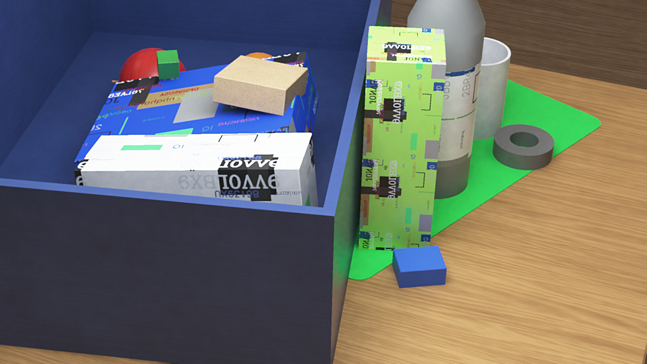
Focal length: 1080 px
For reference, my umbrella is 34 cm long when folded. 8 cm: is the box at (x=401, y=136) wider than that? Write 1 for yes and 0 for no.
0
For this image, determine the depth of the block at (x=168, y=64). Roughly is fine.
112 cm
